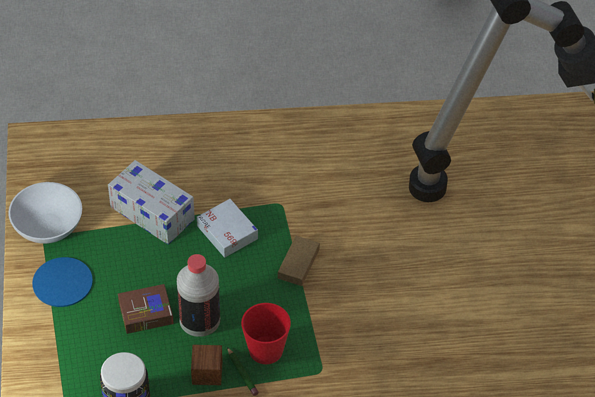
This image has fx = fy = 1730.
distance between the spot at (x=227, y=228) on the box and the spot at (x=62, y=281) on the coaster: 30 cm
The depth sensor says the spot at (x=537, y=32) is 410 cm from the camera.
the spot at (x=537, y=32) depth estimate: 410 cm
